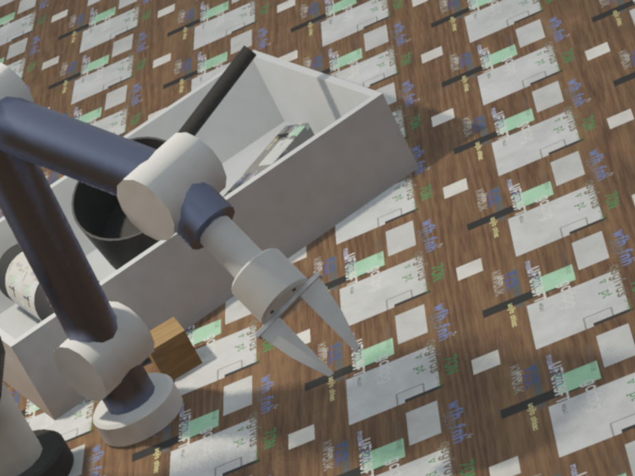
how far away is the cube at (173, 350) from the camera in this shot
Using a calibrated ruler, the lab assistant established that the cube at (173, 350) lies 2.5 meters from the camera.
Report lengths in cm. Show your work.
Depth = 250.0 cm (as stated)
No estimate is needed, so the answer is 250.0 cm.
